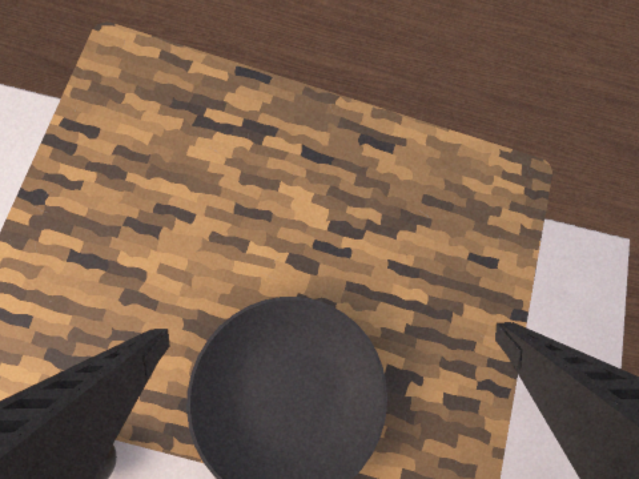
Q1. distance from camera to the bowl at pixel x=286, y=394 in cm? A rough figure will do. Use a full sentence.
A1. Relative to the camera, the bowl at pixel x=286, y=394 sits at a depth of 41 centimeters.

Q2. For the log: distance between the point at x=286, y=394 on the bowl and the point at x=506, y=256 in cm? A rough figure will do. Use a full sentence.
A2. The direct distance between the point at x=286, y=394 on the bowl and the point at x=506, y=256 works out to 26 centimeters.

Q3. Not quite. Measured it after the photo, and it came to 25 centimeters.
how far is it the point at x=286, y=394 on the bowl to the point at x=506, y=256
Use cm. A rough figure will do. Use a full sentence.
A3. The direct distance between the point at x=286, y=394 on the bowl and the point at x=506, y=256 works out to 25 centimeters.

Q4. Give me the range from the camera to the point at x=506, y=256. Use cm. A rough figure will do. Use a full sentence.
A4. The point at x=506, y=256 sits 44 centimeters from the camera.

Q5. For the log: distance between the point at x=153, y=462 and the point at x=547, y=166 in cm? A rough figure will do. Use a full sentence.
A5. Between the point at x=153, y=462 and the point at x=547, y=166, the distance is 47 centimeters.

